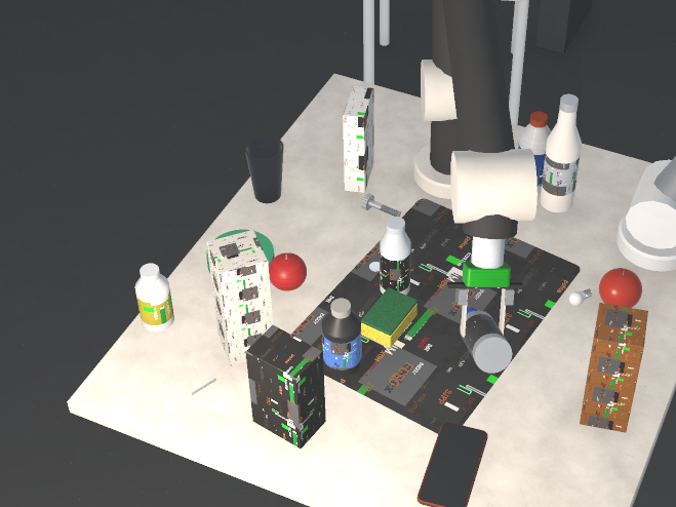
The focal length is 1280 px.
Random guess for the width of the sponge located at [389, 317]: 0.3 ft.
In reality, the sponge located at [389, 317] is 0.2 ft wide.
